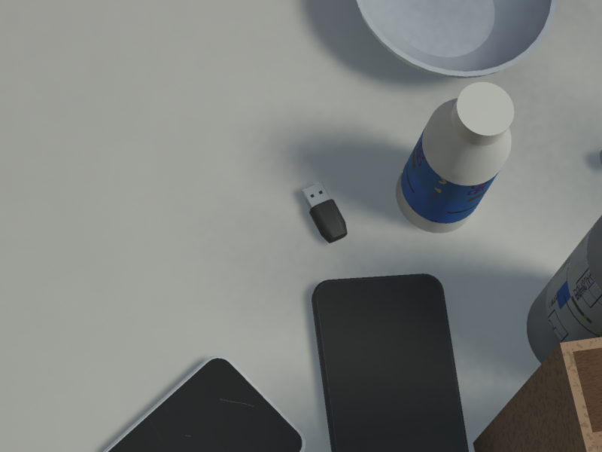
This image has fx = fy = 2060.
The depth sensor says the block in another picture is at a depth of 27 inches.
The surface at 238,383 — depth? Roughly 42.8 inches.
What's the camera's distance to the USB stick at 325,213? Roughly 44.4 inches.
